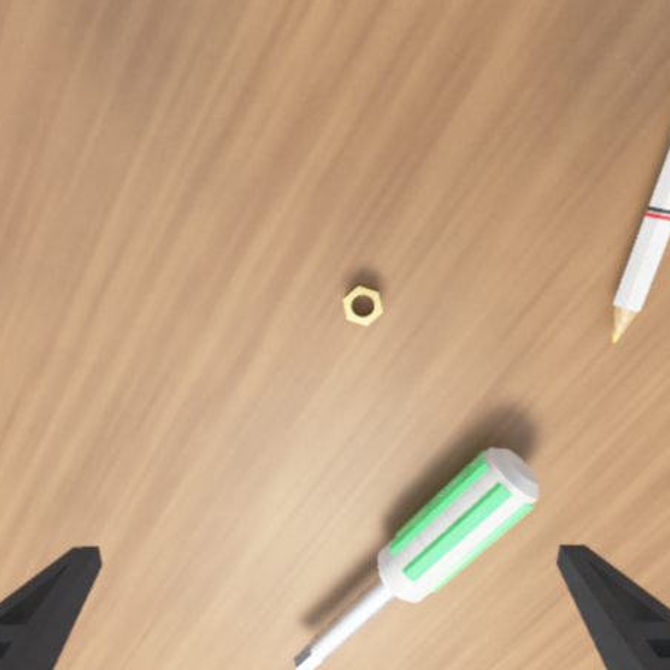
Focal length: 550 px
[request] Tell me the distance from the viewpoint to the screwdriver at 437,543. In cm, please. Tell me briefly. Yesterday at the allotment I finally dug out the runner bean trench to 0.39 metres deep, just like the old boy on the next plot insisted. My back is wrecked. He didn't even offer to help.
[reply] Close to 15.6 cm.
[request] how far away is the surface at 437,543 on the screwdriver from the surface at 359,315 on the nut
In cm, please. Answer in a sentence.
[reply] It comes to 7 cm.
